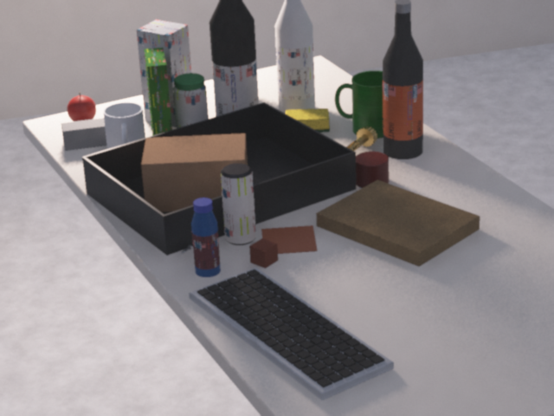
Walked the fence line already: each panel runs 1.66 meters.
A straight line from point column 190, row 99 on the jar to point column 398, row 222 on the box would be 0.57 meters long.
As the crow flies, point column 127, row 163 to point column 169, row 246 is 0.31 meters.
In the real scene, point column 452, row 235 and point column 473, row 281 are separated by 0.12 meters, point to point.
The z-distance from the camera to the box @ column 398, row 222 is 2.39 meters.
